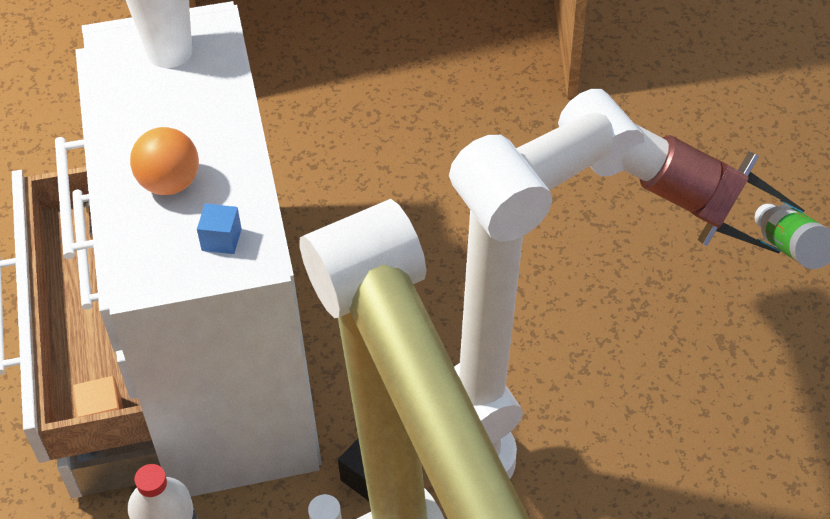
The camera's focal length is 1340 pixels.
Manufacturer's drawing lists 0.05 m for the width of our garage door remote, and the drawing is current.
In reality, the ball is 0.06 m wide.
